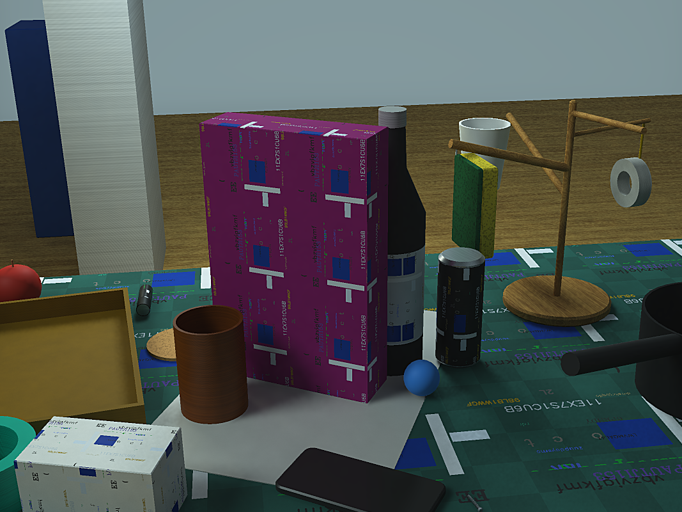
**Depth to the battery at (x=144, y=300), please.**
118.4 centimetres

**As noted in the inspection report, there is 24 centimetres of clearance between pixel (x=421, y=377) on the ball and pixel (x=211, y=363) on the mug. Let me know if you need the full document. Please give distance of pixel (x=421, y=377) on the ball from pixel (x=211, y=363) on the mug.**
24 centimetres

